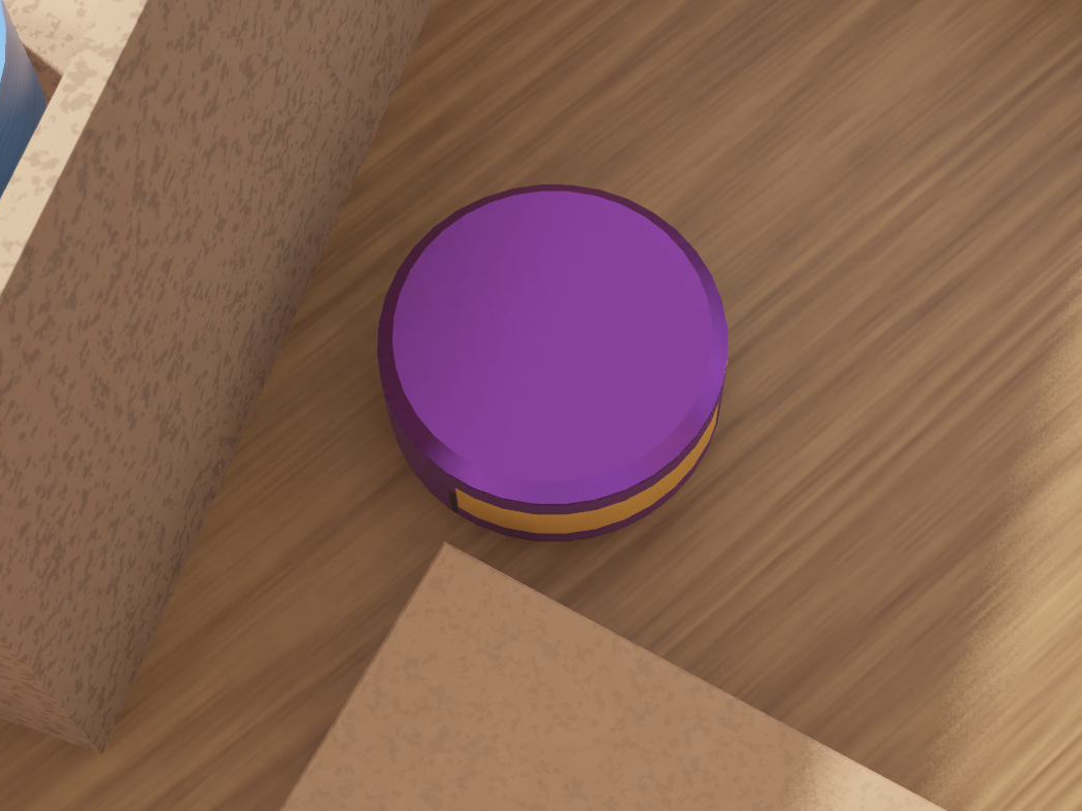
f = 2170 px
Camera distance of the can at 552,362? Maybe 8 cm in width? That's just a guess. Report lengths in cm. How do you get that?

Actual size ≈ 8.3 cm
Edge pixels: (378, 363), (727, 363)
Size in the image = 727 - 378 = 349 px
Depth = focal length · actual size / size in the image = 2170 · 8.3 / 349 = 51.6 cm
